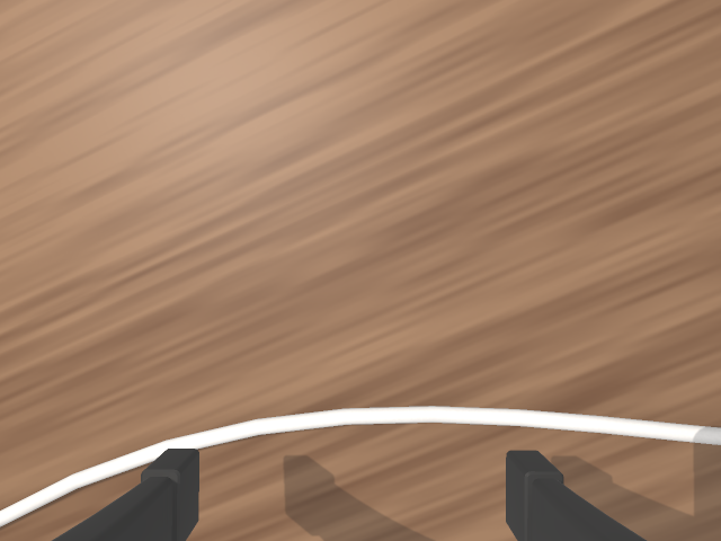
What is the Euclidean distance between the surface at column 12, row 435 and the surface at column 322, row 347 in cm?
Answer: 10.8
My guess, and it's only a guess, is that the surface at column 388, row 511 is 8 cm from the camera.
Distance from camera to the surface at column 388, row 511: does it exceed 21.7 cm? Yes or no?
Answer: no
